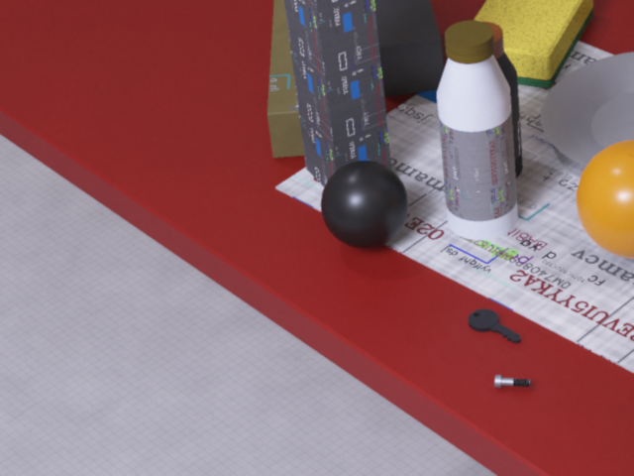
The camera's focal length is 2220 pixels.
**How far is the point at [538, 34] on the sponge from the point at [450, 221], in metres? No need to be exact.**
around 0.2 meters

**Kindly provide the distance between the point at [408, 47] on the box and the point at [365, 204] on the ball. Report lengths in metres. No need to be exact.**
around 0.2 meters

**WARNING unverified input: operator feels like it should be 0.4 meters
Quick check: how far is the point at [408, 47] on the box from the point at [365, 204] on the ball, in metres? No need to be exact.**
around 0.2 meters

